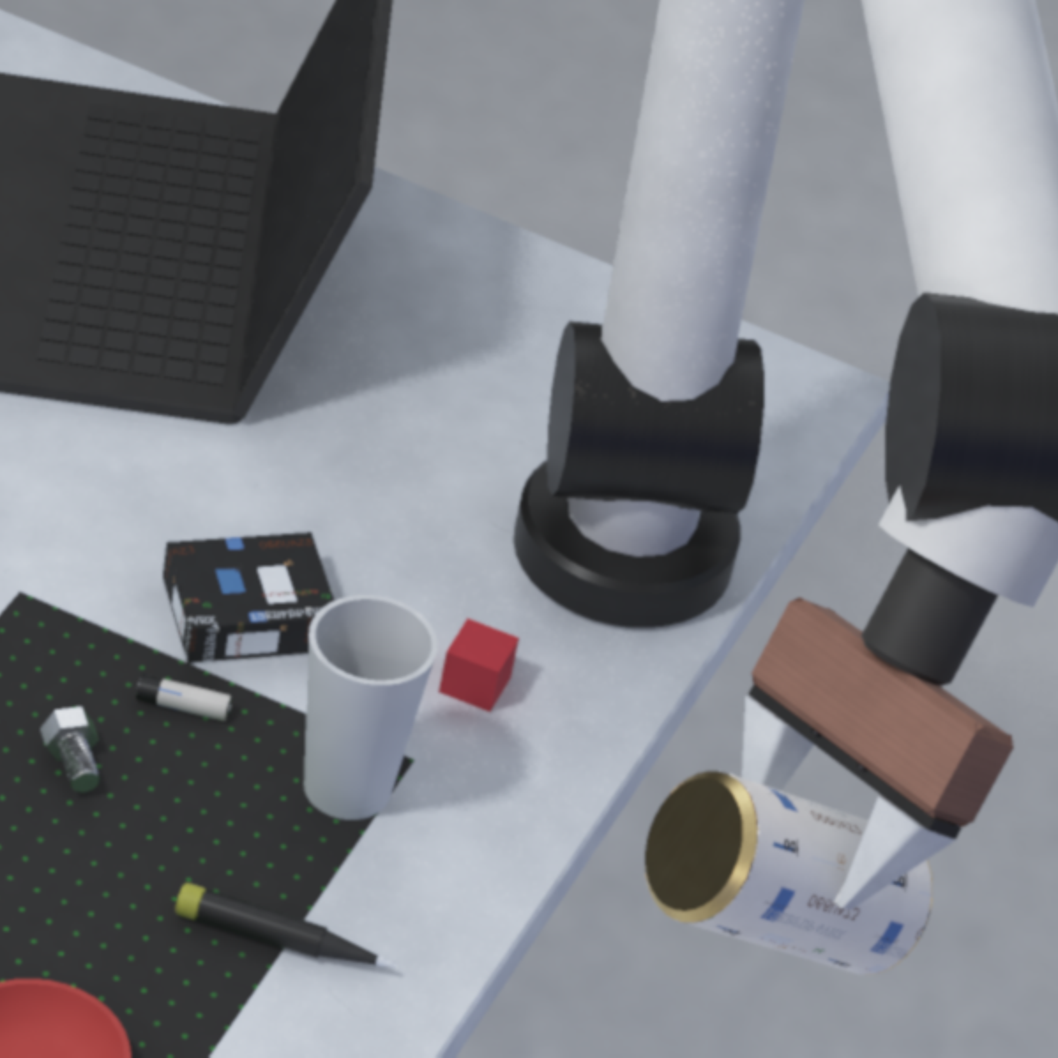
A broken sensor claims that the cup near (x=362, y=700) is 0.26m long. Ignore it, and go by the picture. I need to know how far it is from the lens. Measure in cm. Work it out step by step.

Real size ≈ 12.1 cm
Edges: (365, 816), (375, 595)
Size in pixels = √((375 − 365)² + (816 − 595)²) = 221 px
Focal length ≈ 3770 px
Depth = focal length × real size / size in pixels = 3770 × 12.1 / 221 = 206.4 cm
